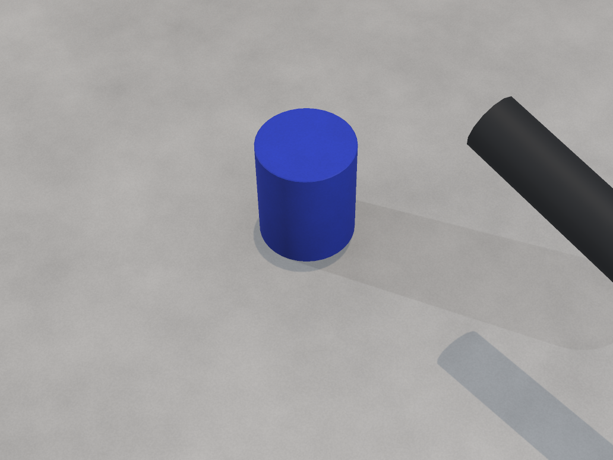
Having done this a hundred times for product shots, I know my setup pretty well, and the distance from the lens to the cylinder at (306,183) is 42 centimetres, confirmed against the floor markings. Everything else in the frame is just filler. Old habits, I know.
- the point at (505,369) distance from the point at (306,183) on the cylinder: 11.2 centimetres
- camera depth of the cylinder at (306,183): 42 centimetres
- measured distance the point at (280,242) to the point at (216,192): 5 centimetres
